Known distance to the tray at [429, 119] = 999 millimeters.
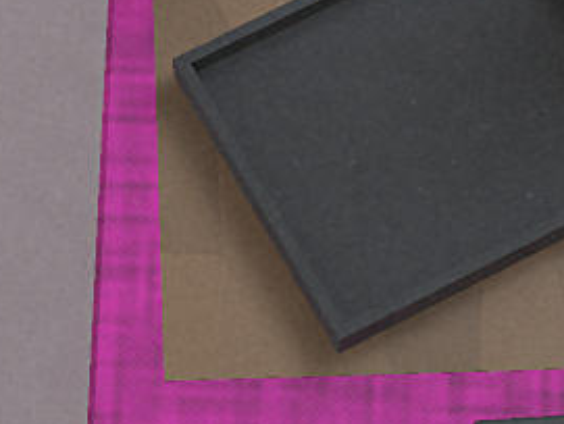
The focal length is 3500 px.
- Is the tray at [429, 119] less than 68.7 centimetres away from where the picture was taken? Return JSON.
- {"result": false}
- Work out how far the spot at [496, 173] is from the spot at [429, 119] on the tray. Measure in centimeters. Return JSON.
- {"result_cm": 2.5}
